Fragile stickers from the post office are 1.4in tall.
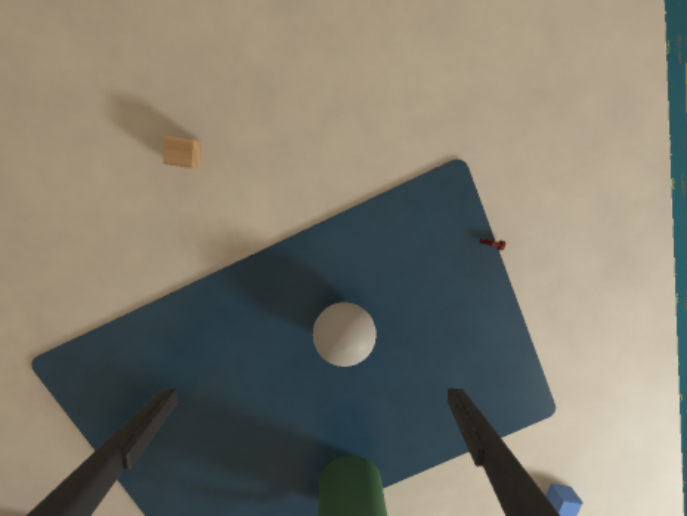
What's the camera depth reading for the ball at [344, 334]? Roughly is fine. 13in
